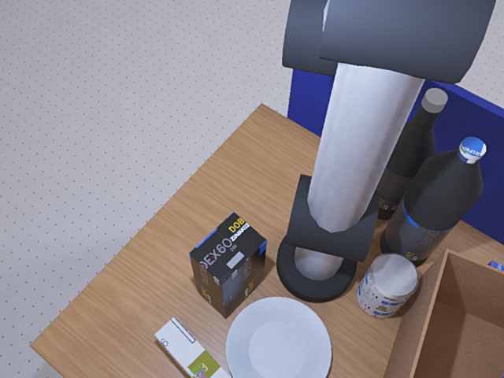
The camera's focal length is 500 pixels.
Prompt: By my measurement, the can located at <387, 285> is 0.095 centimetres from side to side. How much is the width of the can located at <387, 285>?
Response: That 0.095 centimetres doesn't fit this picture. I'd estimate 6.9 centimetres.

